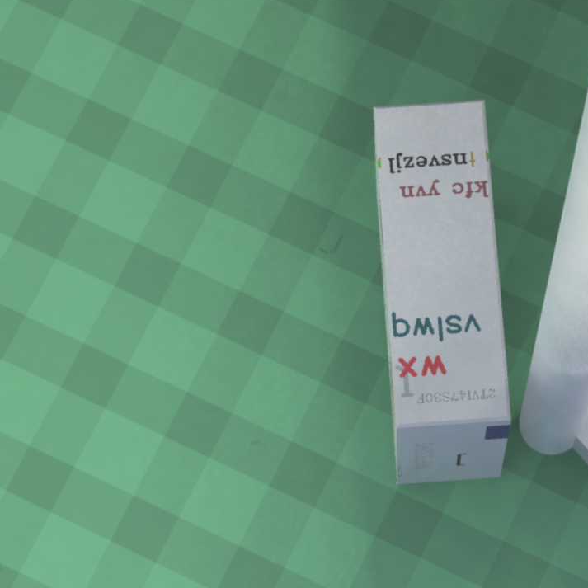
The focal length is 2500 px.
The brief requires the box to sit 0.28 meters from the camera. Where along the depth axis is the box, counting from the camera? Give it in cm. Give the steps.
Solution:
True size: about 2.8 cm
Opposite edges: (384, 295), (499, 287)
Apparent size = sqrt((499 - 384)^2 + (295 - 287)^2) = 115 px
Depth = focal length * true size / apparent size = 2500 * 2.8 / 115 = 60.9 cm
